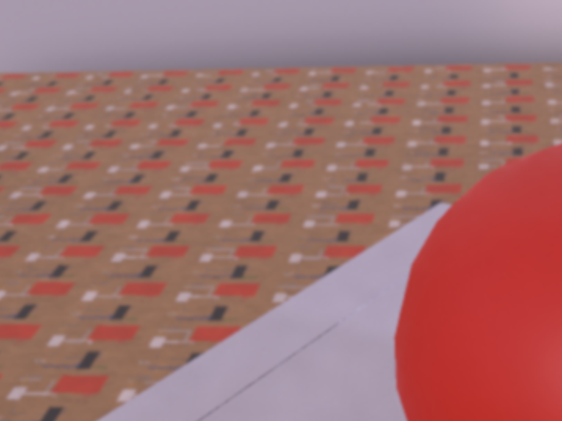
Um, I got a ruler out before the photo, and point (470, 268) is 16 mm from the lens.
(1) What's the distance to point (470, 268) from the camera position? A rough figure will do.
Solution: I think there's been a mix-up: it looks like 16 cm, not 16 mm.
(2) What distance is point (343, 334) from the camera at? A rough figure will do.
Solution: Its depth is about 25 cm.
